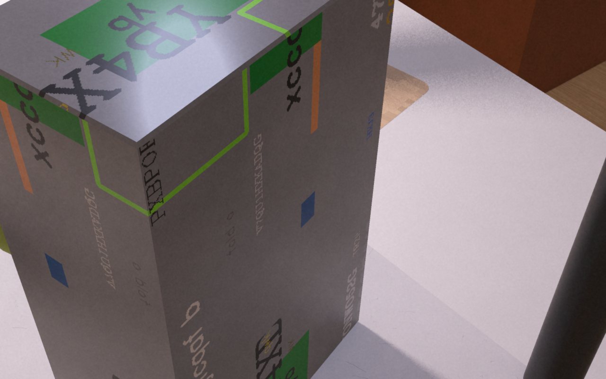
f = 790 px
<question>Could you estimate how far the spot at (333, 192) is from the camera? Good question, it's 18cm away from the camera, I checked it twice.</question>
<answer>18cm</answer>
